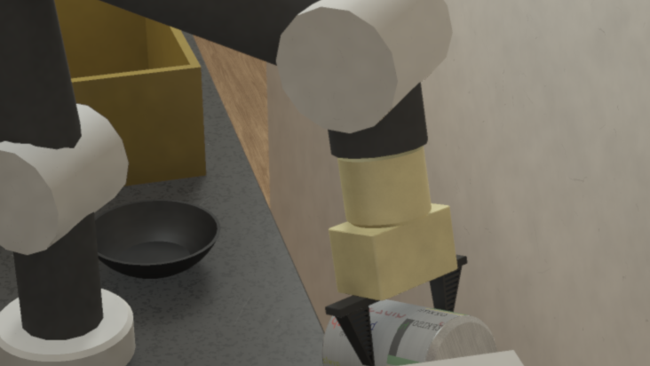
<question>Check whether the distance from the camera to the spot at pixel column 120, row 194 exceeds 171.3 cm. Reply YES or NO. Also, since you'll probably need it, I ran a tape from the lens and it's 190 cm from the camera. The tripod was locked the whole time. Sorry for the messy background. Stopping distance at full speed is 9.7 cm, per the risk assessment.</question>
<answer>YES</answer>
